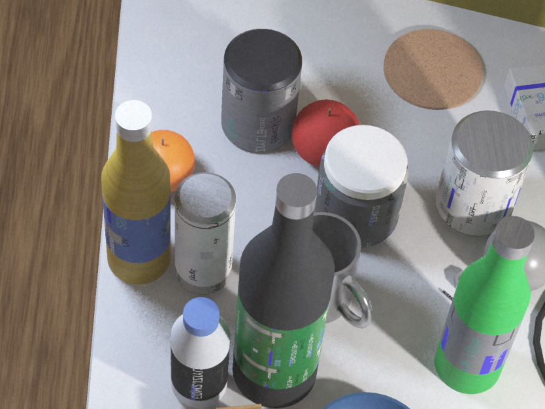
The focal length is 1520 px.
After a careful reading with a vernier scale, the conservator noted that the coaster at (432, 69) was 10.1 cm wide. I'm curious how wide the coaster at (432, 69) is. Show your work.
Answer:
Physical size = 10.1 cm (given)
No estimate is needed, so the answer is 10.1 cm.
